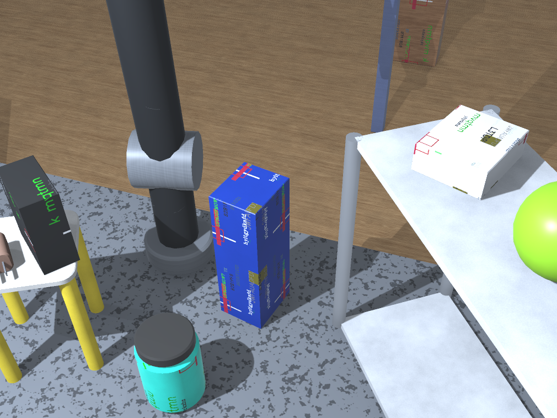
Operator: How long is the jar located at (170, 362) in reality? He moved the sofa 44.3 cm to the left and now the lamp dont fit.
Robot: 11.6 cm
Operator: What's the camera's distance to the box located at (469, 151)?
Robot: 57.2 cm
